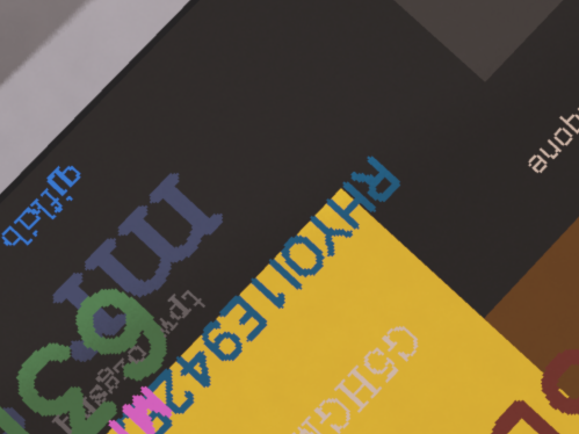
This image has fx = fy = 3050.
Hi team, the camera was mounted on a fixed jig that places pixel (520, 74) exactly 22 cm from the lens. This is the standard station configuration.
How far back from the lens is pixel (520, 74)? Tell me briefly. The depth is 22 cm.
